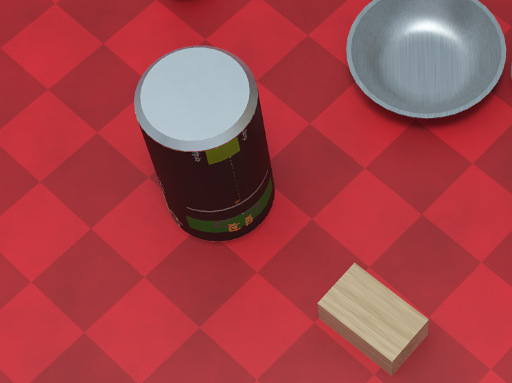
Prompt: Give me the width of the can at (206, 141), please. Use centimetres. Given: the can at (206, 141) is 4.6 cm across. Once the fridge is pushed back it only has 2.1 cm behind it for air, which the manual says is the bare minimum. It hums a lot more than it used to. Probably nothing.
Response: Based on your figure, 4.6 cm.

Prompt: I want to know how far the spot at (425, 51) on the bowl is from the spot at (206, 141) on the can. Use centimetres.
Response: Straight line: 15.4 cm.

